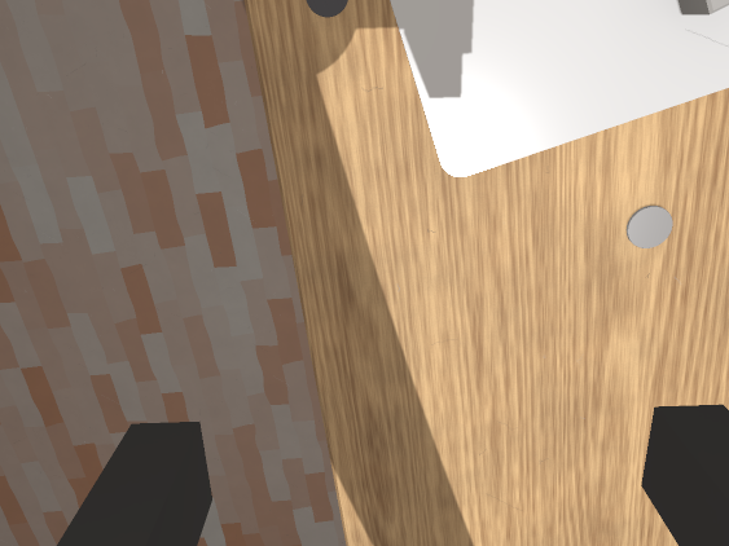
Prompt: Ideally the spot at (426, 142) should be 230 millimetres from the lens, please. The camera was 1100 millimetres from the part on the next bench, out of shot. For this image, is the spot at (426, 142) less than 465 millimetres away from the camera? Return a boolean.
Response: True

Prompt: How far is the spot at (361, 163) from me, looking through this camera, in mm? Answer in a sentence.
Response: It's 297 millimetres away.

